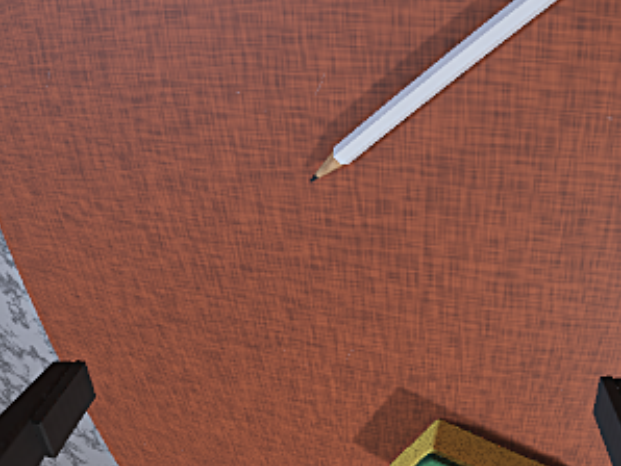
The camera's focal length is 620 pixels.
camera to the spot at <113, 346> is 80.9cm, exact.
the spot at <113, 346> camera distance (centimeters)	80.9
